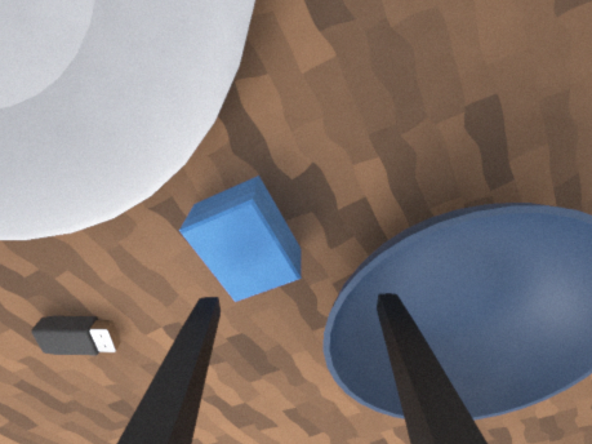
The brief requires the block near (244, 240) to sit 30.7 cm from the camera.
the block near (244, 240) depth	13.7 cm.
